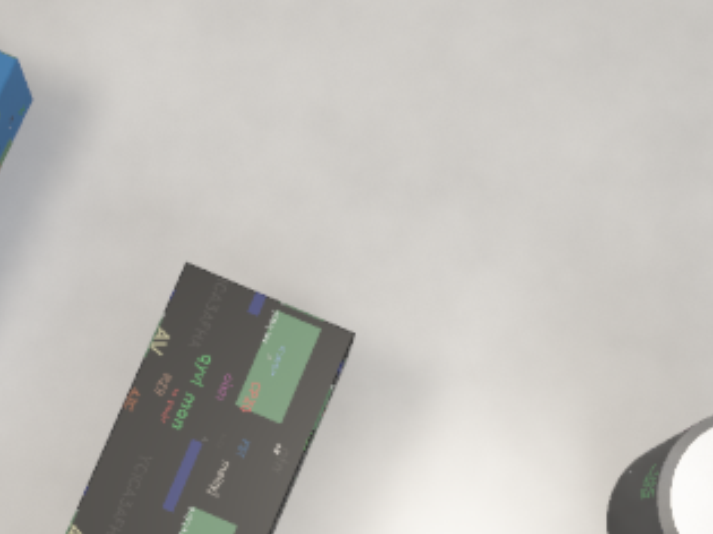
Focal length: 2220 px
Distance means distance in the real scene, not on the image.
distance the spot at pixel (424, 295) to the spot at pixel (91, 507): 176 millimeters
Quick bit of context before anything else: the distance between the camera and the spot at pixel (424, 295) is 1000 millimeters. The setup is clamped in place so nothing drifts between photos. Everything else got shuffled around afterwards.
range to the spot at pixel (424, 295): 1000 millimeters
